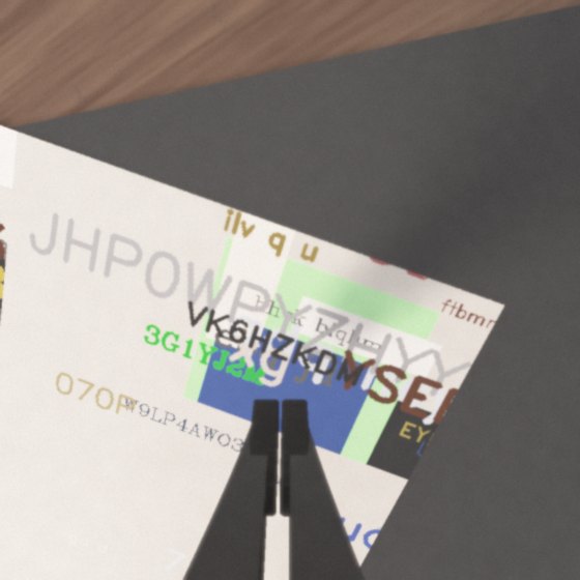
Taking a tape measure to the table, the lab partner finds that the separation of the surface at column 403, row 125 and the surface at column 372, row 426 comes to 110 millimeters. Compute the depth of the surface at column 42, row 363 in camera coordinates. 182 millimeters
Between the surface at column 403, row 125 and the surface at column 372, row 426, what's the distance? 110 millimeters
